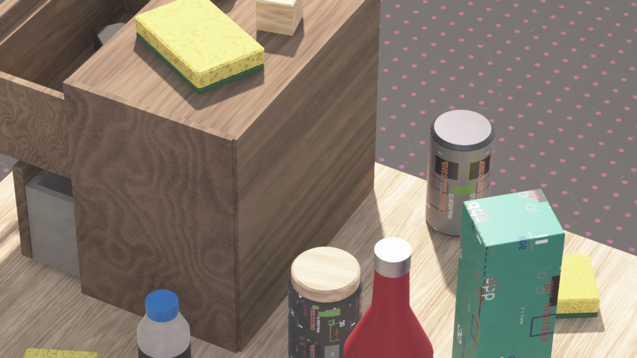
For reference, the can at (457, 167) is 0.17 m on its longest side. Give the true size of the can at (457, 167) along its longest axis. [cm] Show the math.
Physical size: about 17.0 cm (as stated)
No estimate is needed, so the answer is 17.0 cm.
